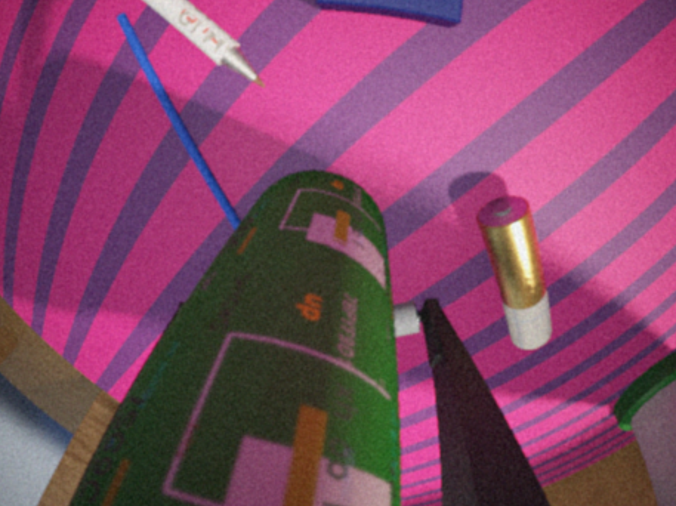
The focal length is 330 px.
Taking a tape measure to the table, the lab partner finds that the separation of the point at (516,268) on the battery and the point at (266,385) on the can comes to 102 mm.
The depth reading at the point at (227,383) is 38 mm.
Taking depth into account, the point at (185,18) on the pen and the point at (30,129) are 116 mm apart.
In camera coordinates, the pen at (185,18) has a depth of 80 mm.
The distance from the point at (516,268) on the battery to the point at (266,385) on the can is 102 mm.
